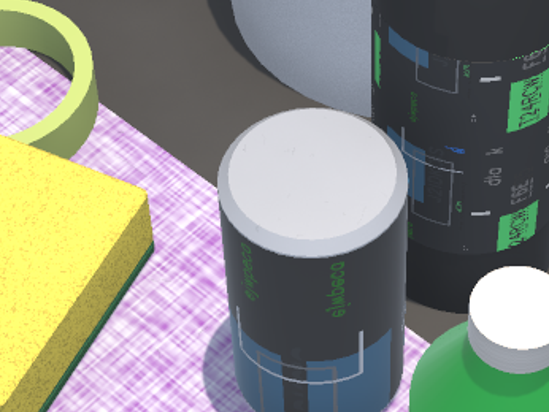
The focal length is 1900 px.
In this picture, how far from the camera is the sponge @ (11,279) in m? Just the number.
0.734
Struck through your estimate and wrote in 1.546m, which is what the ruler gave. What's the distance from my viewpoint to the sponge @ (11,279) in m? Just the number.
1.546
